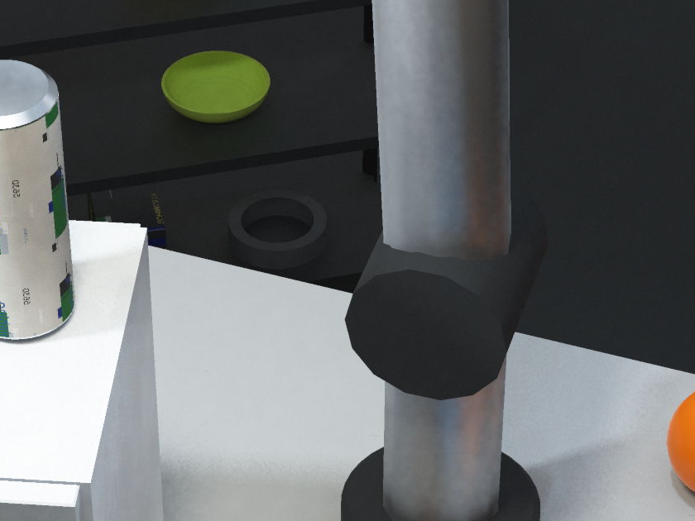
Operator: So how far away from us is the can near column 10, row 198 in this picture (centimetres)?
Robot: Around 121 cm
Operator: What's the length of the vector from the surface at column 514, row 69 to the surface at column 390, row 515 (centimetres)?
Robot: Around 154 cm
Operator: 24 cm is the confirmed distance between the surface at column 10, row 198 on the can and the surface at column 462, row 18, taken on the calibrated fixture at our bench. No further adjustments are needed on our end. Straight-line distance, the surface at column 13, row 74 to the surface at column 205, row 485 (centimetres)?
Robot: Around 44 cm
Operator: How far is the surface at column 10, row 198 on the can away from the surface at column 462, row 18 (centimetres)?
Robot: 24 cm
